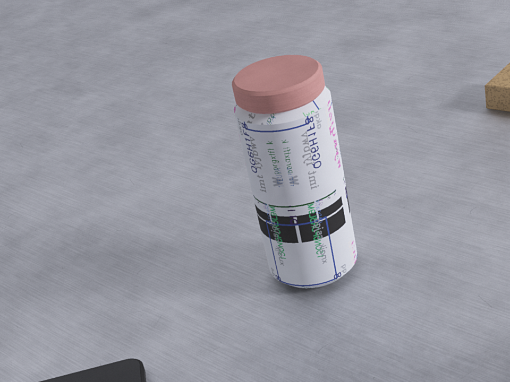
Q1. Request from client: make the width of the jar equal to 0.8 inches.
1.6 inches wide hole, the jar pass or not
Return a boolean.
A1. False

